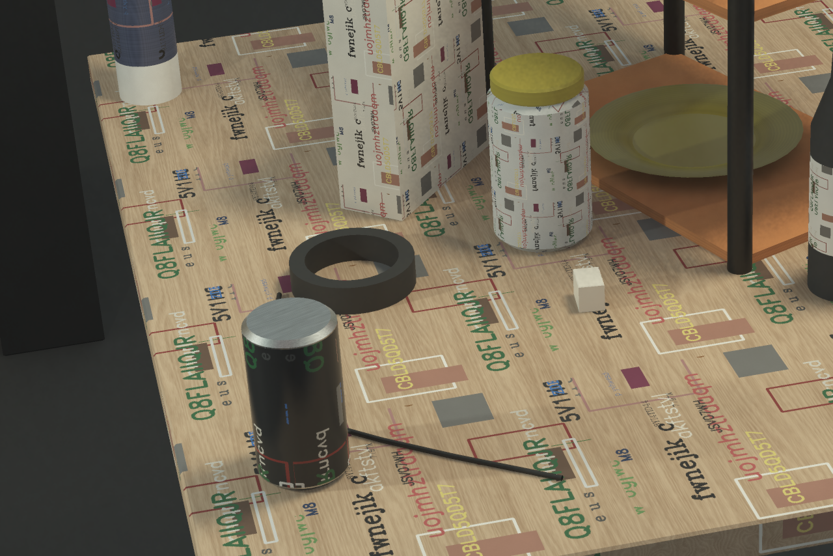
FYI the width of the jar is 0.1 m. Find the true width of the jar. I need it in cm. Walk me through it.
Real size ≈ 10.0 cm (your figure)
Answer: 10.0 cm
